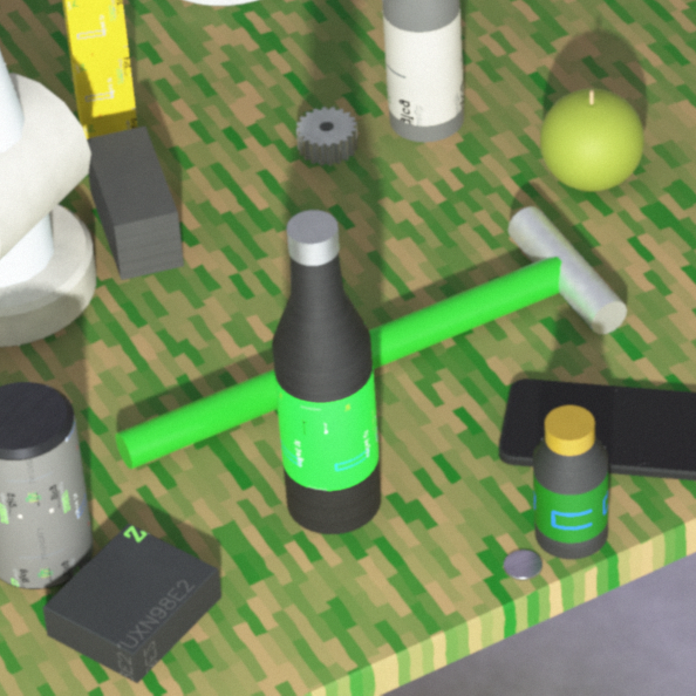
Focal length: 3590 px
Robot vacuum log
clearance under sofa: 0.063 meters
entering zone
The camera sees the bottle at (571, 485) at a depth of 2.2 meters.
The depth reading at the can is 2.2 meters.
